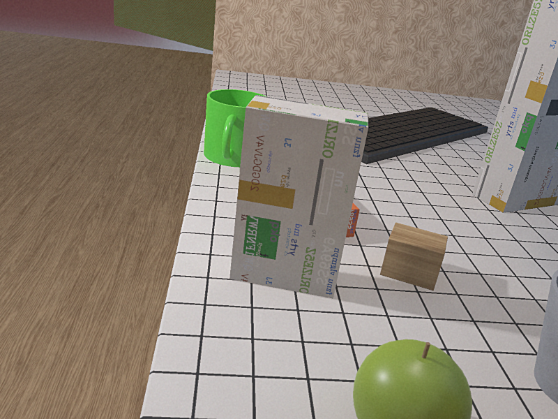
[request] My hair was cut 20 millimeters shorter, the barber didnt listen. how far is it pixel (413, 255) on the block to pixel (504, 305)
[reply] ~94 millimeters
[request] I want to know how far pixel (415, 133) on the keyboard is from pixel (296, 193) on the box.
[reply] 516 millimeters or so.
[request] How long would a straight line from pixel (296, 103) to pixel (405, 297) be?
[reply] 197 millimeters or so.
